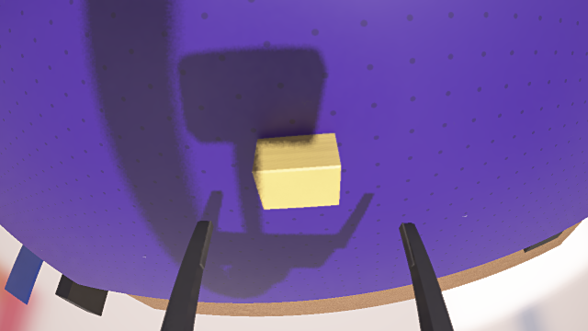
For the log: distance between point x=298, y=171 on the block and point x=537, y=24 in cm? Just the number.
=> 17
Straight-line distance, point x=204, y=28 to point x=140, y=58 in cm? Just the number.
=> 4
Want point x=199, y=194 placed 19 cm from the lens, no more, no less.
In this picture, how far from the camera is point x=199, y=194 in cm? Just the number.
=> 18
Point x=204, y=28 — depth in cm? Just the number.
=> 10
